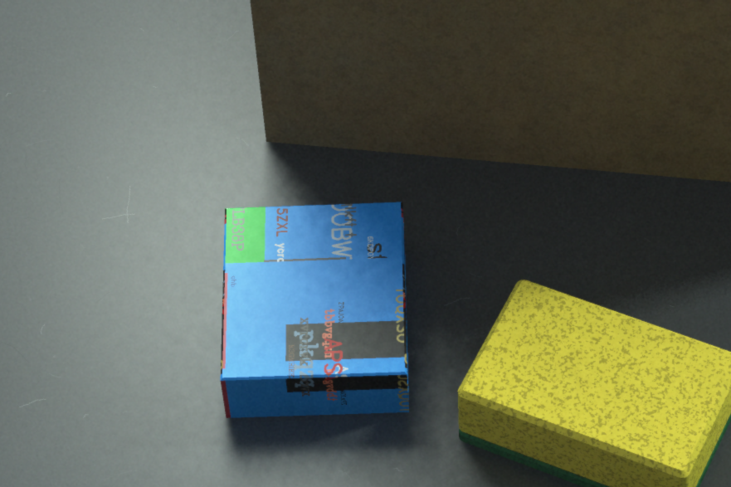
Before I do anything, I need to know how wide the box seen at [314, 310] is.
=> 72mm
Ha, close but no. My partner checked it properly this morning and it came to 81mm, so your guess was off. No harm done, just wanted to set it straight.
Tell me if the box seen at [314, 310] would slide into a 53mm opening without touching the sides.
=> no
